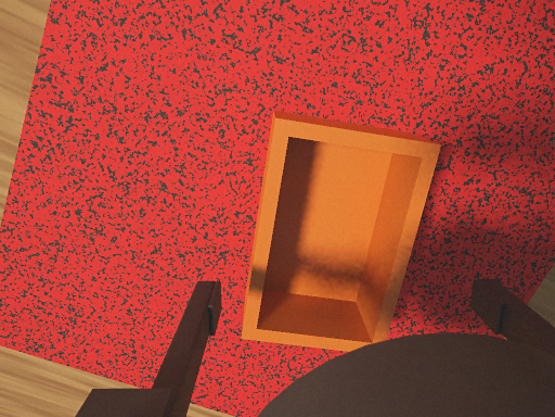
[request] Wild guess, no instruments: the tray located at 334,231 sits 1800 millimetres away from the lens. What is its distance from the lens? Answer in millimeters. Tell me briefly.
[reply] Depth: 199 millimetres.
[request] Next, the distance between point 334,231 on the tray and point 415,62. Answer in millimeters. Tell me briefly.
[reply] Roughly 85 millimetres in a straight line.
